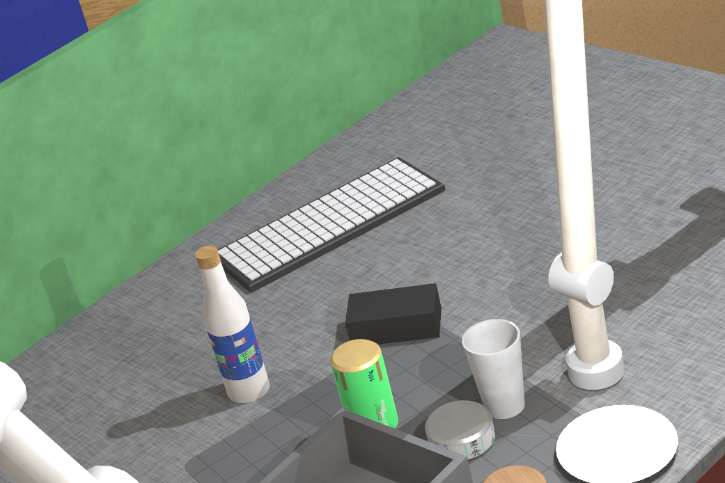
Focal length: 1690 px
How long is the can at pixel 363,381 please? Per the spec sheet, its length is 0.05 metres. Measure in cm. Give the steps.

Actual size = 5.0 cm (from the question)
So the length is 5.0 cm.
